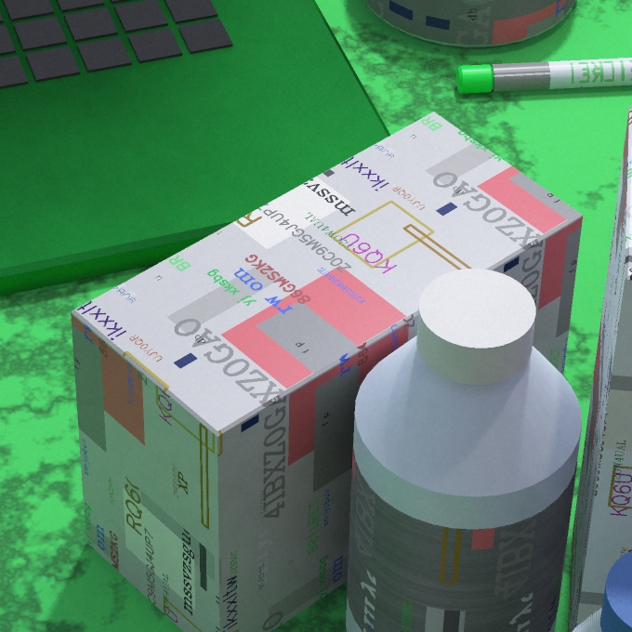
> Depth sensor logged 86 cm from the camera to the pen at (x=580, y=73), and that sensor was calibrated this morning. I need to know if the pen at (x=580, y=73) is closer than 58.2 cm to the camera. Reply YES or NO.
NO
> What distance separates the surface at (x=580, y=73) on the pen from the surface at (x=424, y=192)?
19.5 cm
